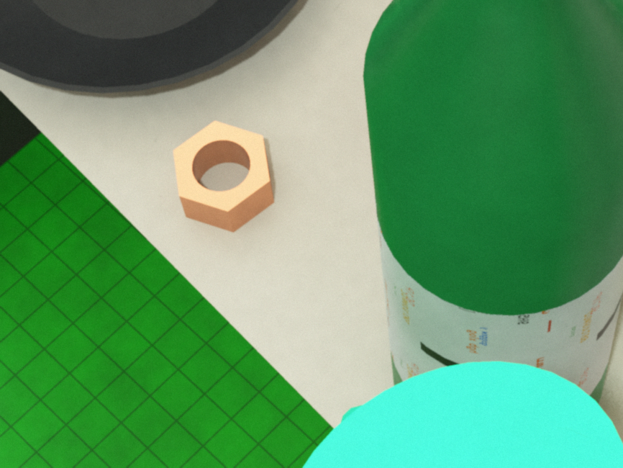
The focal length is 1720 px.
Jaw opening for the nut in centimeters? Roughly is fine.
4 centimetres

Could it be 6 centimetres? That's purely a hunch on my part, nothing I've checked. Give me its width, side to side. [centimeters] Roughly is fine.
4 centimetres

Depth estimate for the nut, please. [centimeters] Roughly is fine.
75 centimetres

